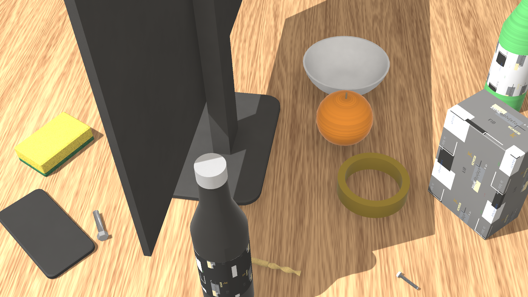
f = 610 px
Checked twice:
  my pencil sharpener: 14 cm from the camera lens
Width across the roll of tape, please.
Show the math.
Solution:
Depth ≈ 80.5 cm
Edges: (337, 178), (407, 192)
Size in pixels = √((407 - 337)² + (192 - 178)²) = 71 px
True size = depth × size in pixels / focal length = 80.5 × 71 / 610 = 9.4 cm
